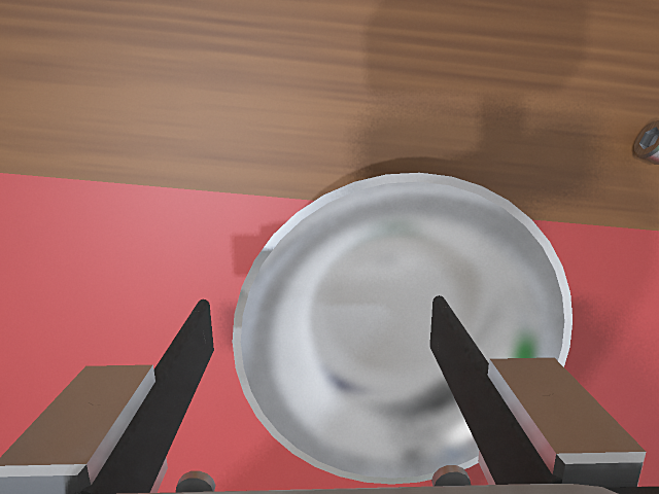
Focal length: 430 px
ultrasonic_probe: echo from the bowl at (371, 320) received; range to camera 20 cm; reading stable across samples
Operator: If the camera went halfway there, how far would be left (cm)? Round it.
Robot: 10 cm
